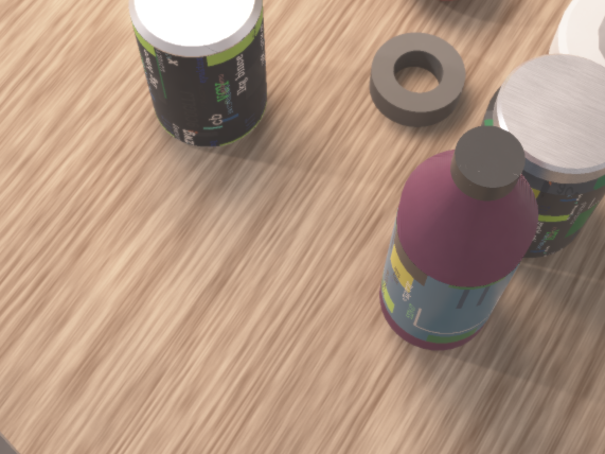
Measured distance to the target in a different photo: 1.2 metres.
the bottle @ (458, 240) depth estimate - 0.434 metres
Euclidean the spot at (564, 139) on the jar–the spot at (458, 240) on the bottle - 0.095 metres
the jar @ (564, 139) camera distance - 0.486 metres
